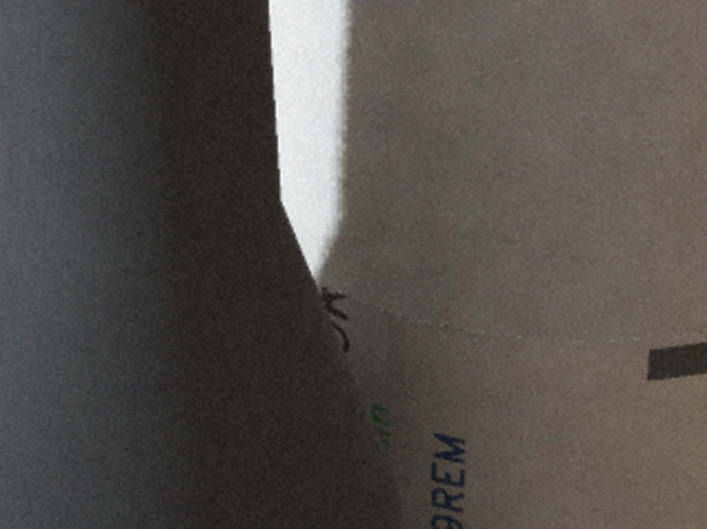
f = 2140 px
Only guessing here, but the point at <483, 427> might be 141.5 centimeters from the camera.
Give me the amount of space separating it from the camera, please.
26.9 centimeters

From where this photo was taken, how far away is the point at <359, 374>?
27.5 centimeters

